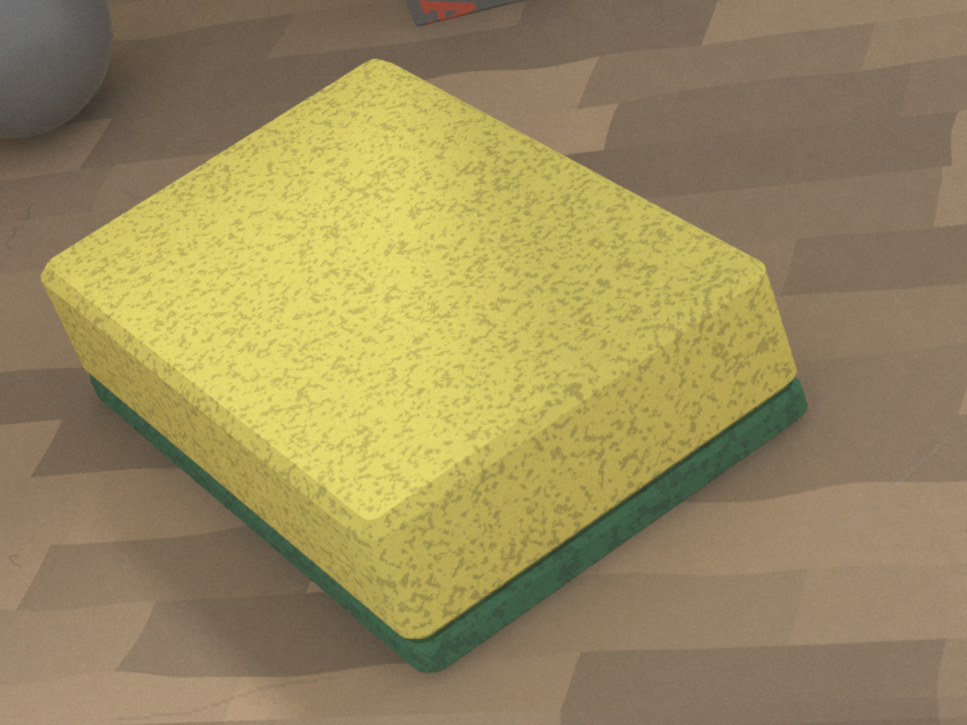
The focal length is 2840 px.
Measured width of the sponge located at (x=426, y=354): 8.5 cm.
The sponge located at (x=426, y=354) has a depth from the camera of 42.9 cm.
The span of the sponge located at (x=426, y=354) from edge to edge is 8.5 cm.
